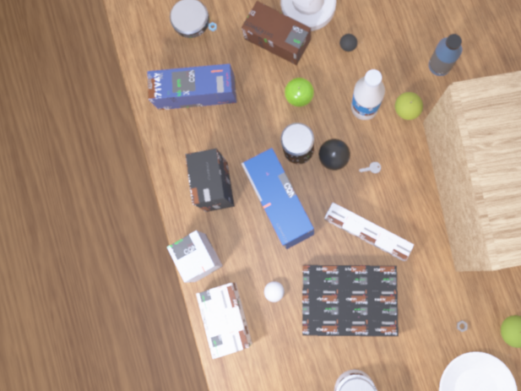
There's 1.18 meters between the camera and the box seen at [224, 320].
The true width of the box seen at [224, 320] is 0.07 meters.
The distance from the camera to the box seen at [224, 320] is 1.18 meters.
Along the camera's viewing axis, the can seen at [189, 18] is 1.35 meters out.
